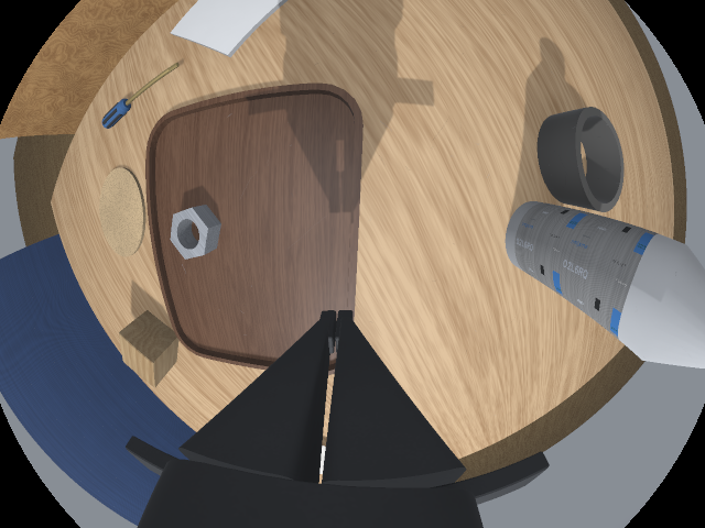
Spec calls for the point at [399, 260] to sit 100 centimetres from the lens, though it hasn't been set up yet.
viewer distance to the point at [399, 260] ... 18.2 centimetres
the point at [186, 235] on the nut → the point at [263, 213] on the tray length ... 7.5 centimetres
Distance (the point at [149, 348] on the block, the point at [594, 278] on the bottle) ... 36.7 centimetres
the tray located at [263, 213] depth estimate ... 16.9 centimetres
